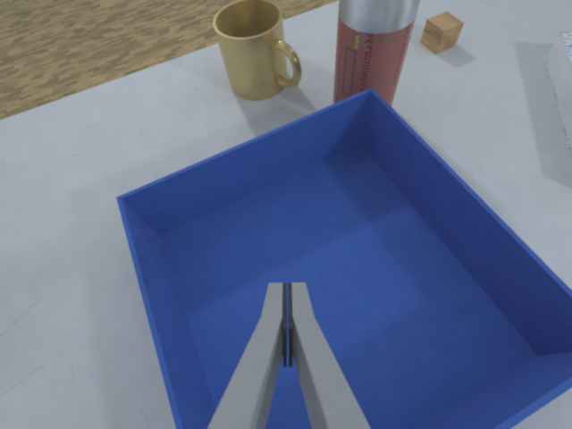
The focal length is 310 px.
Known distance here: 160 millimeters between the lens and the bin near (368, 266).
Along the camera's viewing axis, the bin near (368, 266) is 160 millimeters out.
